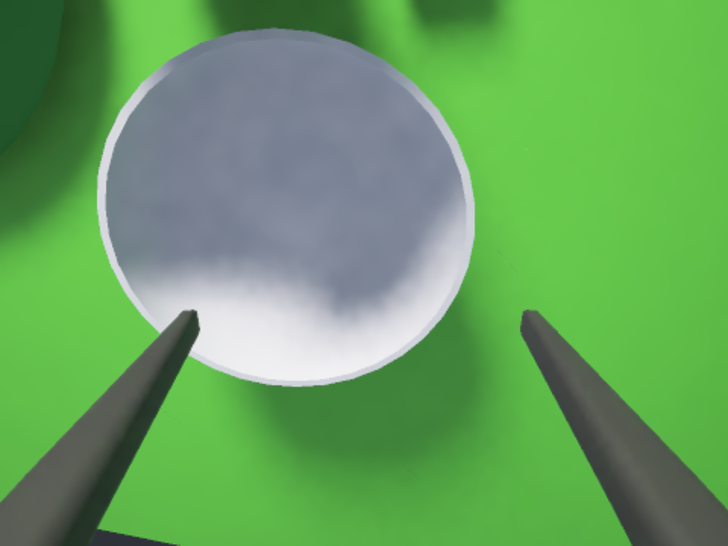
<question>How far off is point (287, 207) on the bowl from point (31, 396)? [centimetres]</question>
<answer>19.6</answer>
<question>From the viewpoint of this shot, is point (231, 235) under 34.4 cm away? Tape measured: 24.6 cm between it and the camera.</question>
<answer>Yes.</answer>
